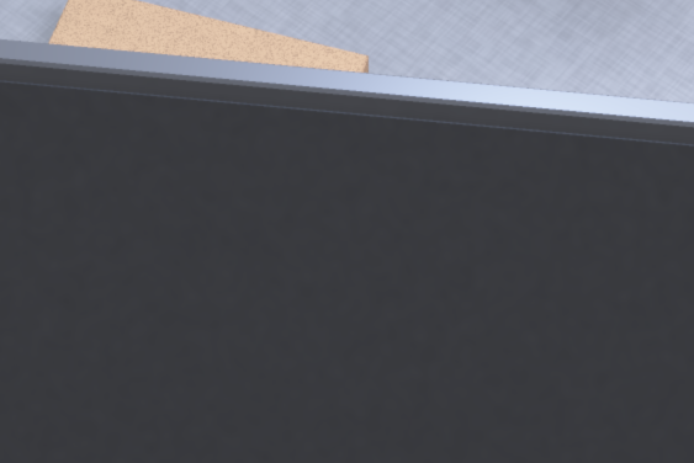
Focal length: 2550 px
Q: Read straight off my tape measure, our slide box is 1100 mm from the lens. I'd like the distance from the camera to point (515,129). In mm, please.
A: approximately 689 mm
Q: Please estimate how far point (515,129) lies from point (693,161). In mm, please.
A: approximately 49 mm
